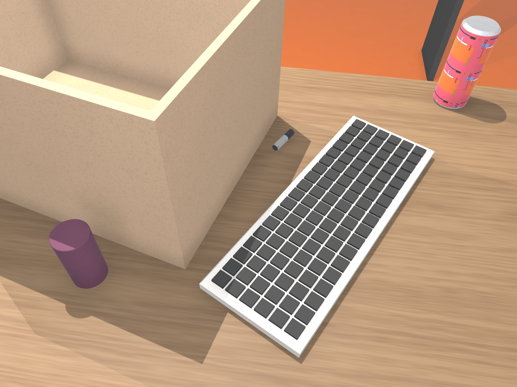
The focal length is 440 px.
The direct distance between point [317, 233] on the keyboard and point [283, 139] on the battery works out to 6.8 inches.
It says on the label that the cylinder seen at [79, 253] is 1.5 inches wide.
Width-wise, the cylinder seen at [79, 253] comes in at 1.5 inches.
